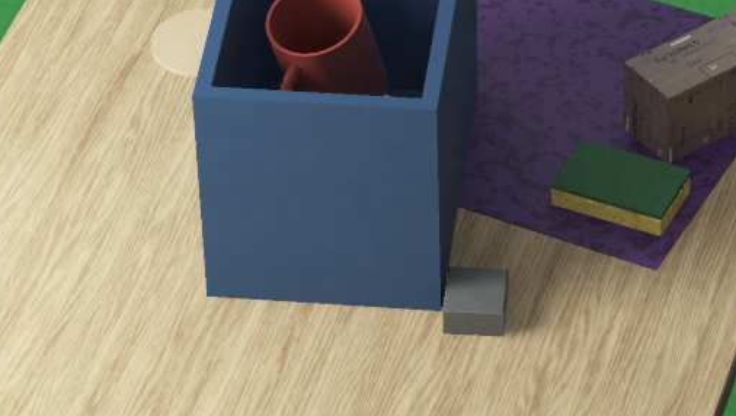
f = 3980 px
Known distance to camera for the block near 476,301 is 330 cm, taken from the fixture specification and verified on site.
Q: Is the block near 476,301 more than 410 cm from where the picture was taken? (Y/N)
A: N
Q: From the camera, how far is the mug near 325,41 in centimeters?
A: 338
